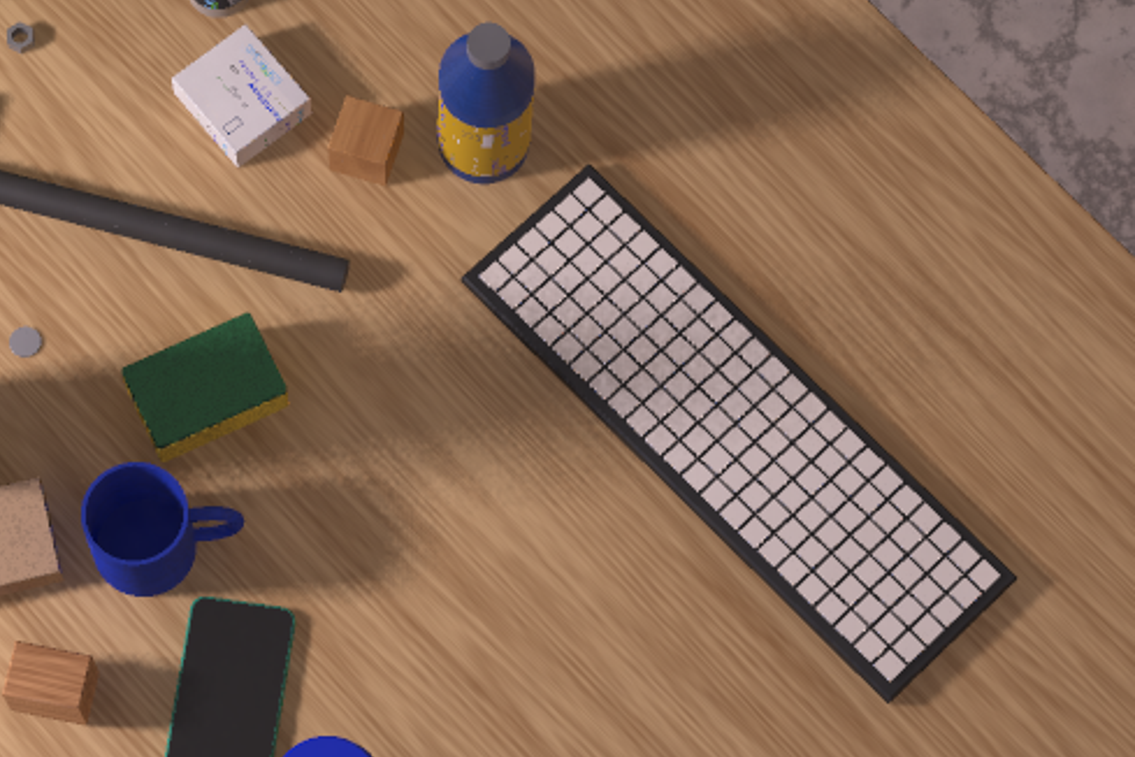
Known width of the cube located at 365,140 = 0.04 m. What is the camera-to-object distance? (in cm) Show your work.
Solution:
Real size = 4.0 cm, as given
Endpoints: (334, 130), (395, 150)
Apparent size = sqrt((395 - 334)**2 + (150 - 130)**2) = 64 px
Focal length ~ 3240 px
Depth = focal length * real size / apparent size = 3240 * 4.0 / 64 = 202.5 cm
